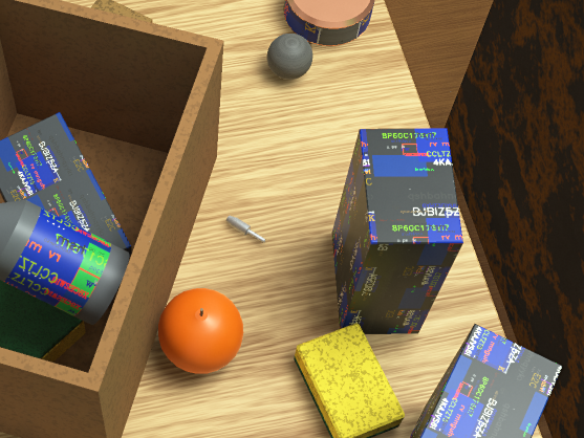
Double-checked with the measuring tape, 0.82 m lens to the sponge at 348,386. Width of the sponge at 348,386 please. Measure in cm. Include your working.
Depth ≈ 82.0 cm (from the question)
Opposite edges: (315, 401), (381, 370)
Size in the image = √((381 - 315)² + (401 - 370)²) = 73 px
Focal length ≈ 1110 px
Real size = depth × size in the image / focal length = 82.0 × 73 / 1110 = 5.4 cm
